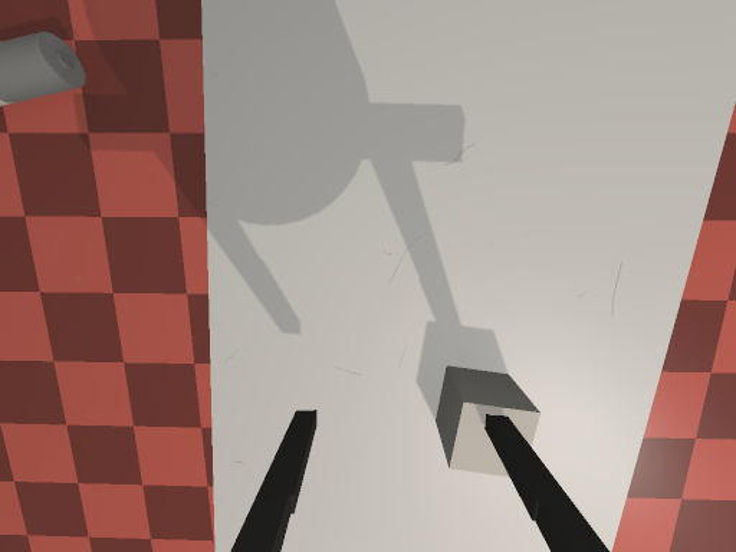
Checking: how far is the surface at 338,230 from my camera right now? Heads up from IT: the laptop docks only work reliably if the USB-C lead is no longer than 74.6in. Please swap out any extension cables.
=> 5.5in
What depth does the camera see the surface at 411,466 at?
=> 6.4in
